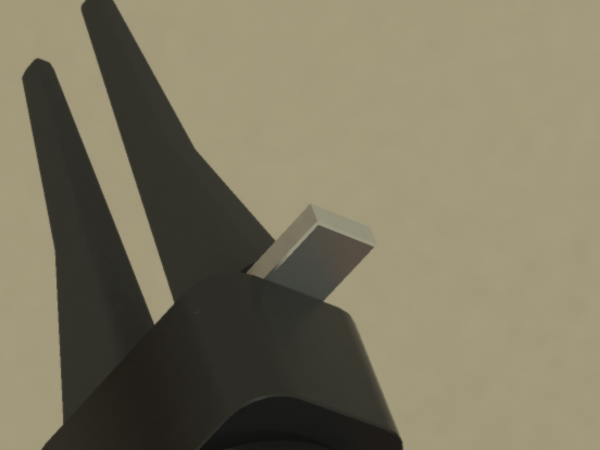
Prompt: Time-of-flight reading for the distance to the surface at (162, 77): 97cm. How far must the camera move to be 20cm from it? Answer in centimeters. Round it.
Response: 77cm

